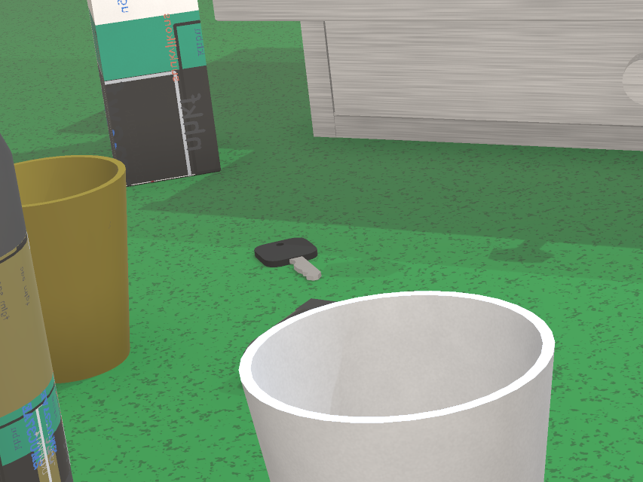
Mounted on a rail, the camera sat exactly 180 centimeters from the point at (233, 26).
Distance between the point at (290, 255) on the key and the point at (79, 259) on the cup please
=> ~20.8 centimeters
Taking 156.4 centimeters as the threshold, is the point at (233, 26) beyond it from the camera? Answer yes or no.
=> yes
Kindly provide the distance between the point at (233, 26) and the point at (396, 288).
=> ~93 centimeters
